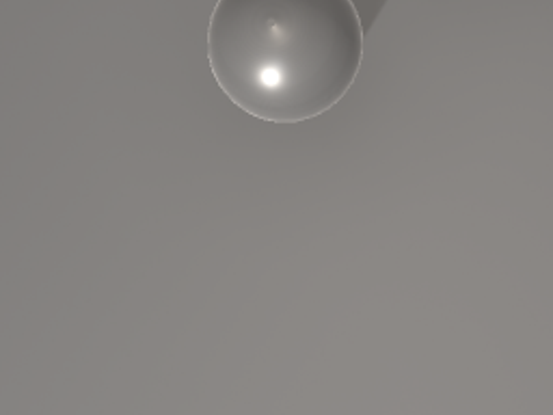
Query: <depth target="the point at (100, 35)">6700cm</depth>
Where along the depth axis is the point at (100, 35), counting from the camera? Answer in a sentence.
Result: Roughly 34cm. The 6700cm figure must have the wrong number or unit.
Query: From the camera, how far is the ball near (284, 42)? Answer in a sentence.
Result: Its depth is about 29cm.
